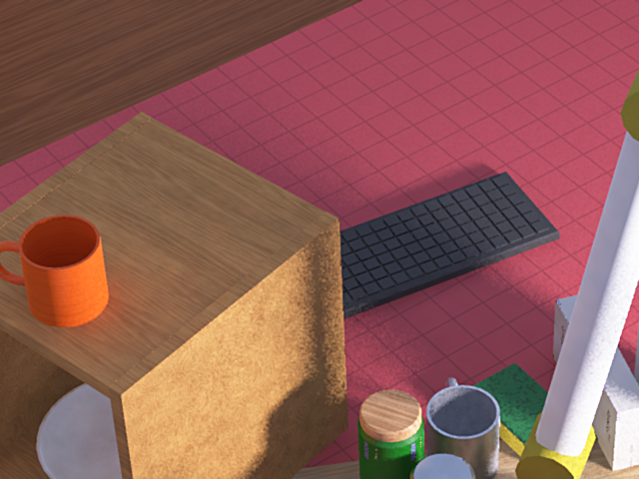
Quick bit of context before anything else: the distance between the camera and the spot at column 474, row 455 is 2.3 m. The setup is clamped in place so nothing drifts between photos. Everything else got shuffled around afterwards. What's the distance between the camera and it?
Depth: 2.3 m.
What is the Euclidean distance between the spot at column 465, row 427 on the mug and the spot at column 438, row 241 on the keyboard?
0.3 m
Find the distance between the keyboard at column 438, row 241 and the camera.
The camera is 2.6 m from the keyboard at column 438, row 241.
